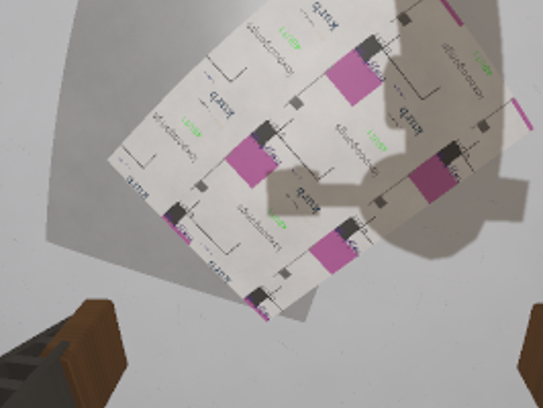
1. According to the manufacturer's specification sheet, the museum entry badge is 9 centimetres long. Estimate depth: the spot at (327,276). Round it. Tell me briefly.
41 centimetres, roughly.
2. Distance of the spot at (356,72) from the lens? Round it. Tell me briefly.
The depth is 35 centimetres.
